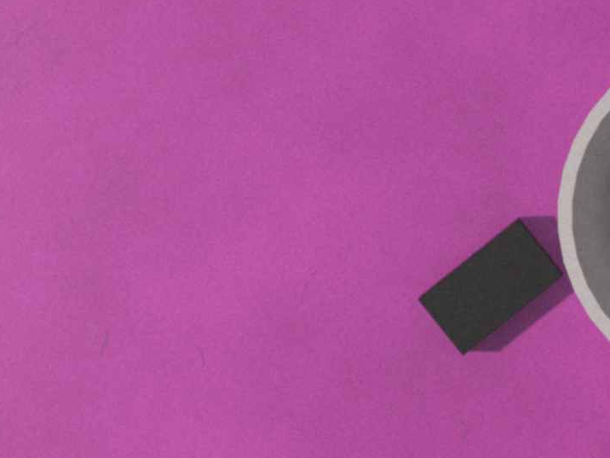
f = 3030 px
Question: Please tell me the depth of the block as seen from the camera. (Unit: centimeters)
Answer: 73 centimeters

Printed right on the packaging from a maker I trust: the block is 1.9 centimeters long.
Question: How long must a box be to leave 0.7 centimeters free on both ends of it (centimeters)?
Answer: 3.3 centimeters

